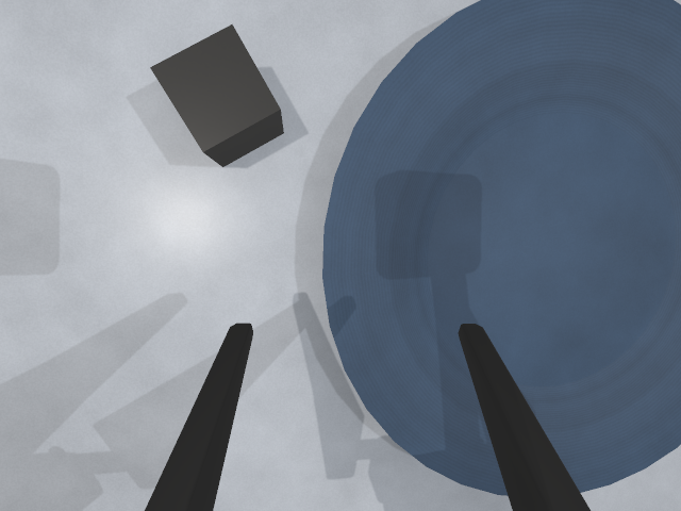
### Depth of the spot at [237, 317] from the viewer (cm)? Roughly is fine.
15

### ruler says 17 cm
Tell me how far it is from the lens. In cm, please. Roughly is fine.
17

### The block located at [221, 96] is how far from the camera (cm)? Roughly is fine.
13

